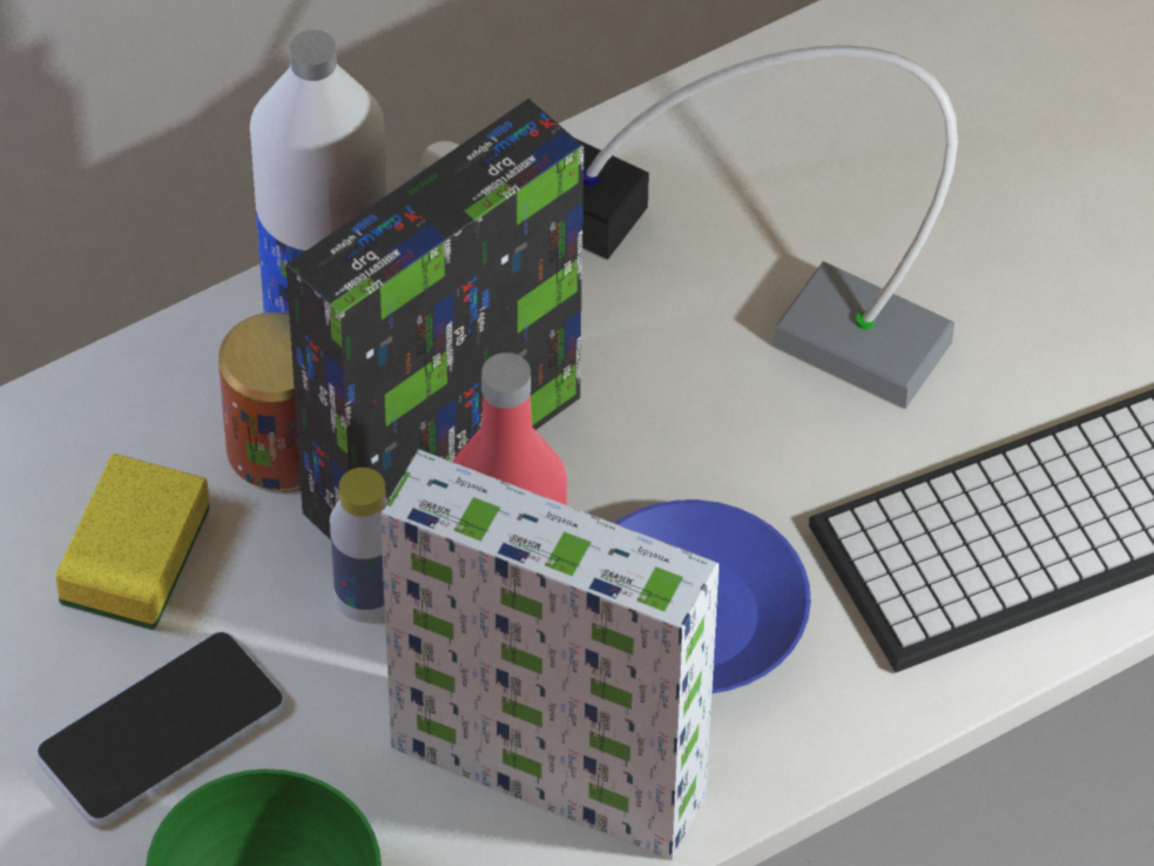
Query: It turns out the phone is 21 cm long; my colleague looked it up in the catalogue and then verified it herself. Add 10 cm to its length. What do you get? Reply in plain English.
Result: That comes to 31 cm.
